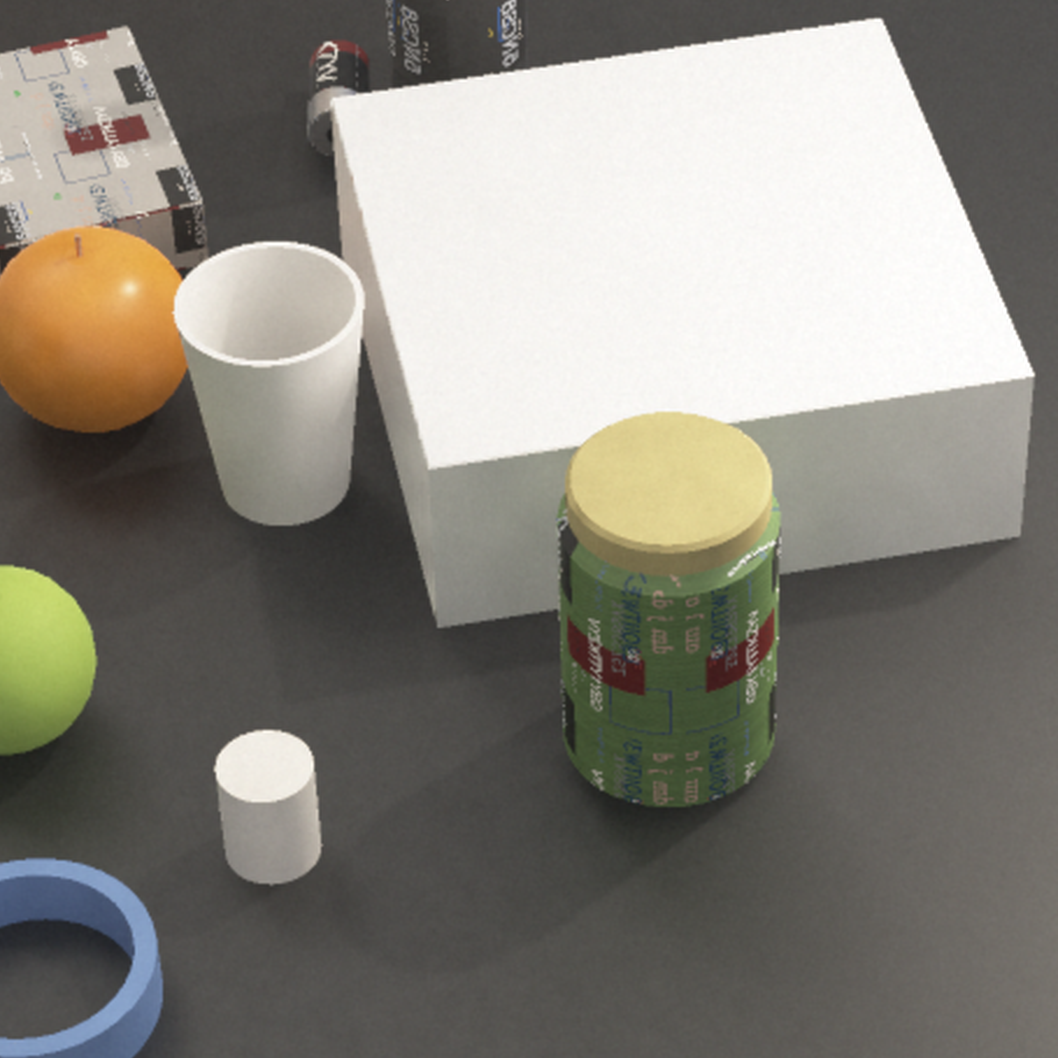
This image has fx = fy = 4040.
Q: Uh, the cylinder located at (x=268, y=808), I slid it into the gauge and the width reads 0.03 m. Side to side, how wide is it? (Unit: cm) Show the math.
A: Physical size = 3.0 cm (given)
No estimate is needed, so the answer is 3.0 cm.
